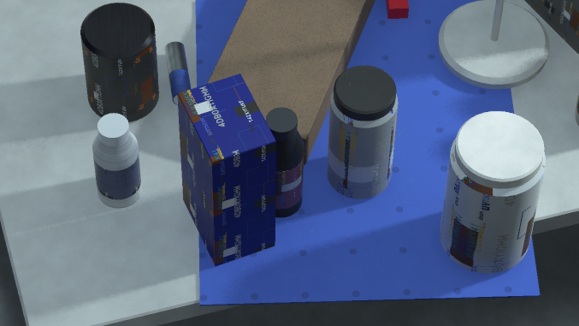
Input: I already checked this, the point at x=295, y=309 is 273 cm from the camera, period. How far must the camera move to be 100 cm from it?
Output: 173 cm
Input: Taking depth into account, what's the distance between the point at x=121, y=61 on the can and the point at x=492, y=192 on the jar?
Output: approx. 40 cm
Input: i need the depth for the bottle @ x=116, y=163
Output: approx. 182 cm
